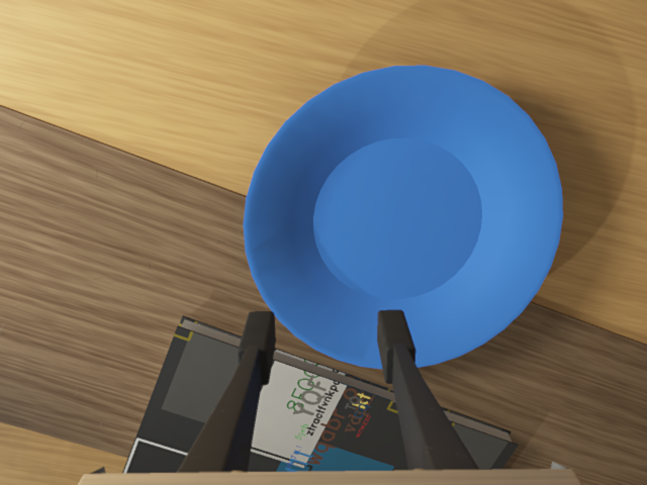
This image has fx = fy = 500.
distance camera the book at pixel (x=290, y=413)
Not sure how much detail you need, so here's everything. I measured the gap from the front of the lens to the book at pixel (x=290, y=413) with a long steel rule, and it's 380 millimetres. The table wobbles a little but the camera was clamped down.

380 millimetres

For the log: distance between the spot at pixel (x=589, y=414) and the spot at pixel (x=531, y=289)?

about 150 millimetres

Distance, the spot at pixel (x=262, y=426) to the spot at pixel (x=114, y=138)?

about 234 millimetres

